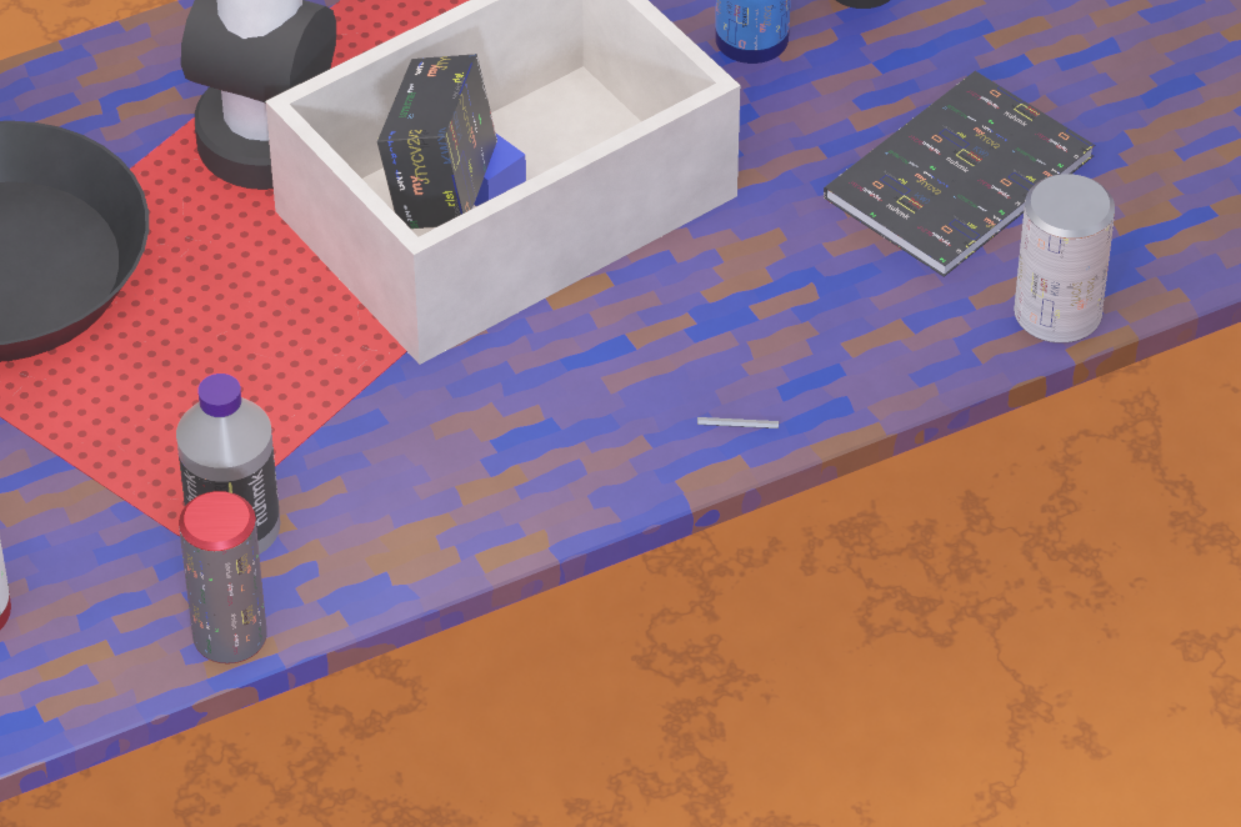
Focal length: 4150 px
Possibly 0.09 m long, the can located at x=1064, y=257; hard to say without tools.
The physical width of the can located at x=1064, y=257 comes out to 0.06 m.
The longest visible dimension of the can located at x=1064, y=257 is 0.13 m.
